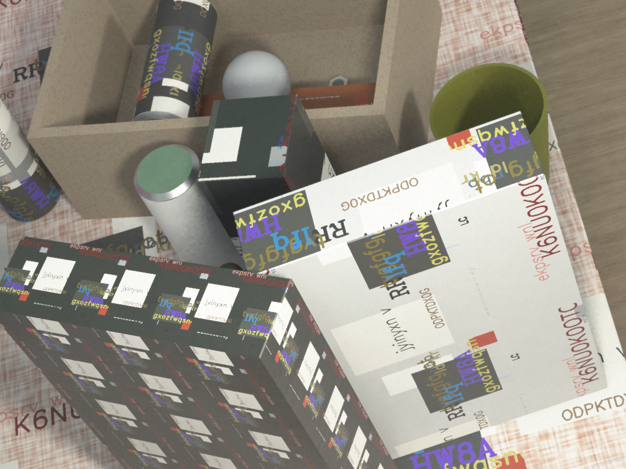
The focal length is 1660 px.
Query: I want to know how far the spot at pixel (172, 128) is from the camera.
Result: Around 130.7cm.
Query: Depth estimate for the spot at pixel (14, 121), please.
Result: Somewhere near 138.6cm.
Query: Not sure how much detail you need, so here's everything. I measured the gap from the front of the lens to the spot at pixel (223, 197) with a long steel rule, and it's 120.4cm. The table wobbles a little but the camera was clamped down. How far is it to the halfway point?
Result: Going by the figure you gave, it's 60.2cm.
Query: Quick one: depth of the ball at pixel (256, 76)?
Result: Depth: 134.7cm.
